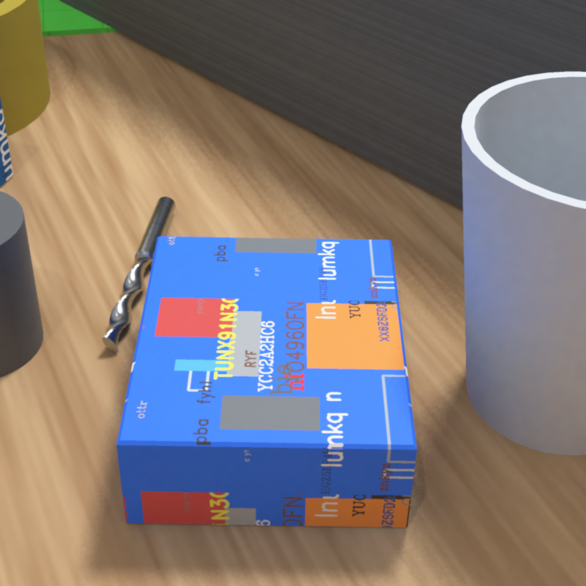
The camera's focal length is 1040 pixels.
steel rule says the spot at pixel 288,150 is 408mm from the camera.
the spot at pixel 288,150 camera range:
408mm
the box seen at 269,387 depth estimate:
256mm
